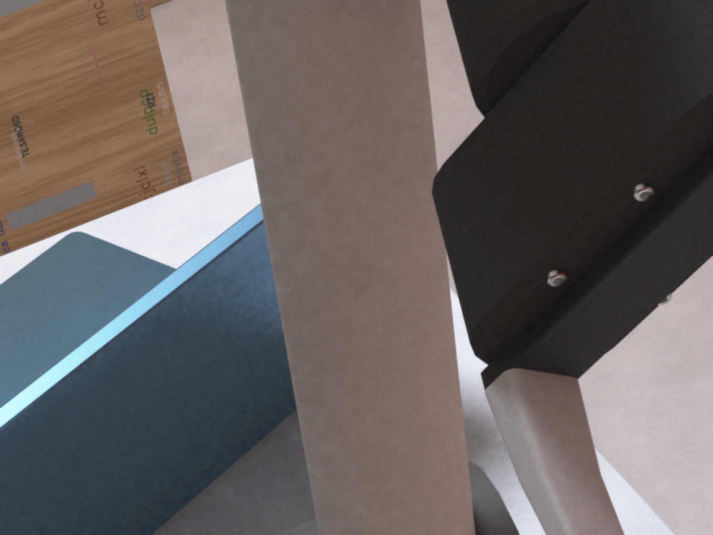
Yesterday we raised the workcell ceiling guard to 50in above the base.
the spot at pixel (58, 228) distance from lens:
69in.
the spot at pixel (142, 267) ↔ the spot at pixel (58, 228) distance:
18.8in.
